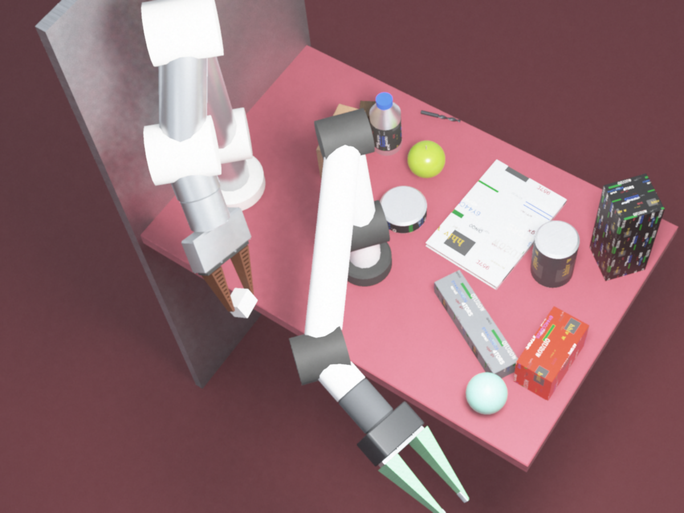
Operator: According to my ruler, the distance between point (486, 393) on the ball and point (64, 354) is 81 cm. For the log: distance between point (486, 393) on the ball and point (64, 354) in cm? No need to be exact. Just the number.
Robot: 81
